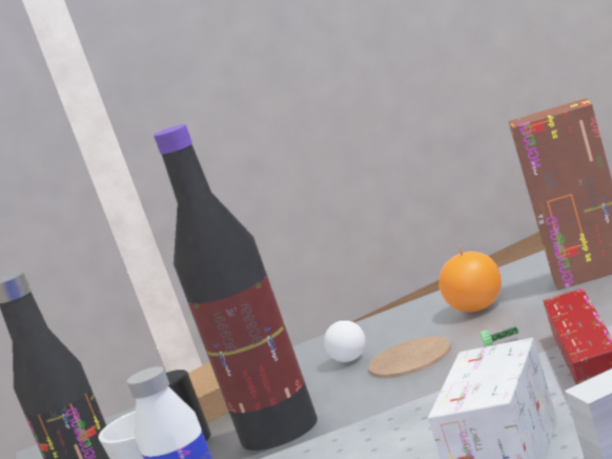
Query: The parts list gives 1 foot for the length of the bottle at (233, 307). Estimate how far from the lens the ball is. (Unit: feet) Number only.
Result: 5
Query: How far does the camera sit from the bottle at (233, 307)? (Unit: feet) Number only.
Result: 4
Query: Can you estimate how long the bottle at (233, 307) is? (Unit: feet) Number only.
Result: 1
